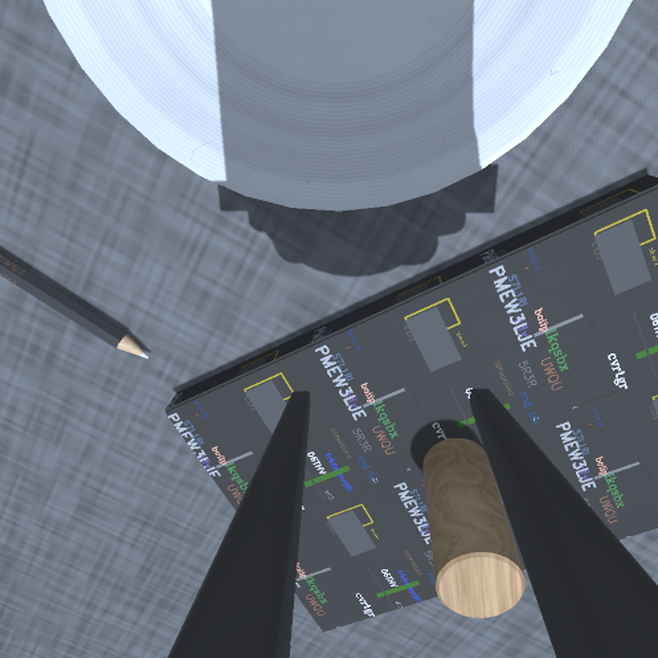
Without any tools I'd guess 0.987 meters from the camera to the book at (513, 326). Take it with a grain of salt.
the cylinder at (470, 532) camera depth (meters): 0.175
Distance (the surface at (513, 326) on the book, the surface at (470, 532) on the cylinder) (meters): 0.078
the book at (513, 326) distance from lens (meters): 0.205
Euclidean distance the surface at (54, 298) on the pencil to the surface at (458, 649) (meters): 0.273
